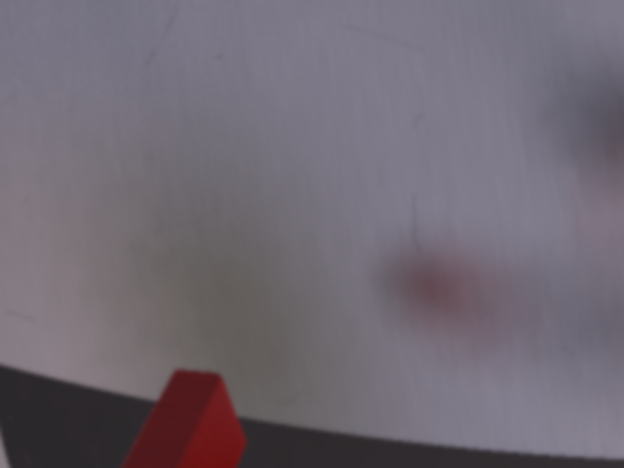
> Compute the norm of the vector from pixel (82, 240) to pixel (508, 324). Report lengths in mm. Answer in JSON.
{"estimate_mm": 154}
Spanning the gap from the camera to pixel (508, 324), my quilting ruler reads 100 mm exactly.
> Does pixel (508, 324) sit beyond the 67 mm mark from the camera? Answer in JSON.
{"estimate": true}
